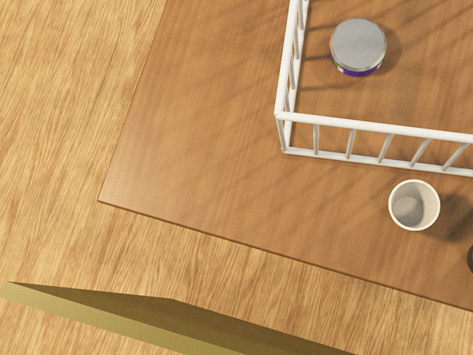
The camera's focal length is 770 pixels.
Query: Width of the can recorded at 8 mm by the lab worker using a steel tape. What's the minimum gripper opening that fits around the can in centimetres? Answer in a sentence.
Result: 8 mm can't be right. It looks like about 8 centimetres.
